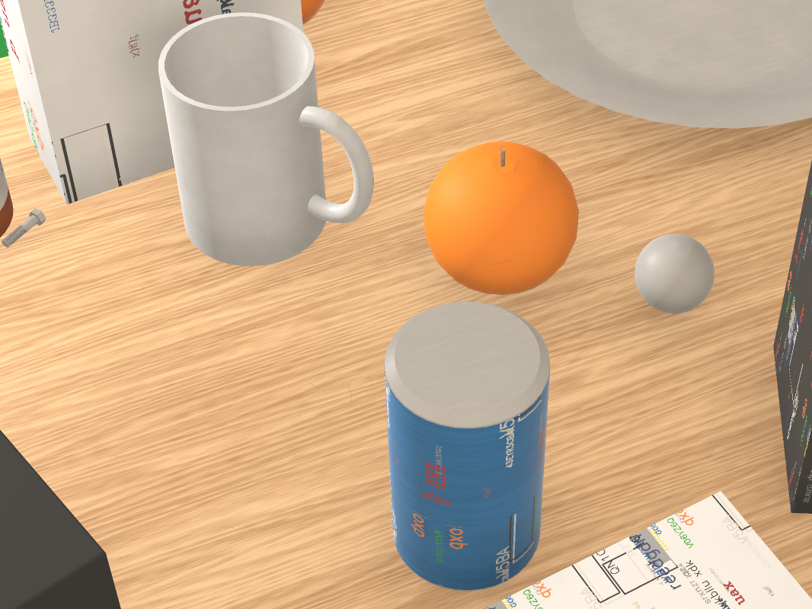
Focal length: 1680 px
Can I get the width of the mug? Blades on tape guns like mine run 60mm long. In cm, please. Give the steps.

Distance from the camera: about 81.9 cm
Edge pixels: (172, 151), (346, 122)
Span in the image = sqrt((346 - 172)^2 + (151 - 122)^2) = 176 px
Actual span = distance from the camera * span in the image / focal length = 81.9 * 176 / 1680 = 8.6 cm
